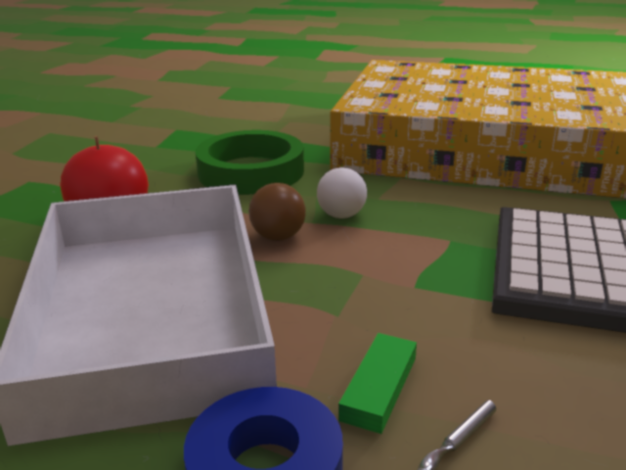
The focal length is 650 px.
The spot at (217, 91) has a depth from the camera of 843 mm.
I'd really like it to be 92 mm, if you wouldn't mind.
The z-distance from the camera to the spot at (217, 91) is 843 mm.
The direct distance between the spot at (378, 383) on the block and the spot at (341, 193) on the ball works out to 196 mm.
